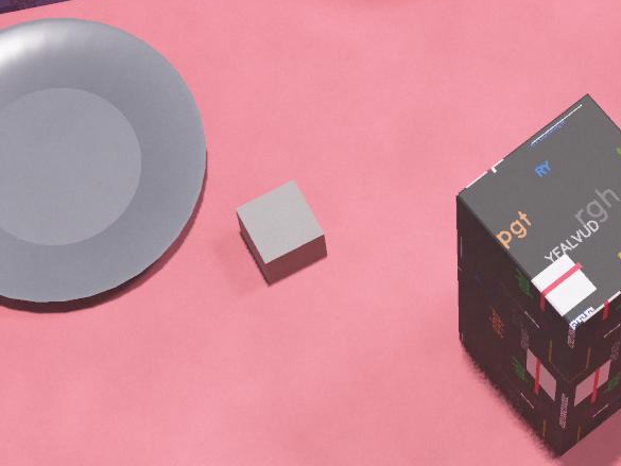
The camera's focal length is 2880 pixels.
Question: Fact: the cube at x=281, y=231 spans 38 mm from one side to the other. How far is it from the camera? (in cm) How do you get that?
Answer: Real size ≈ 3.8 cm (given)
Endpoints: (250, 247), (314, 215)
Size in the image = √((314 - 250)² + (247 - 215)²) = 72 px
Distance from the camera = focal length × real size / size in the image = 2880 × 3.8 / 72 = 152.0 cm
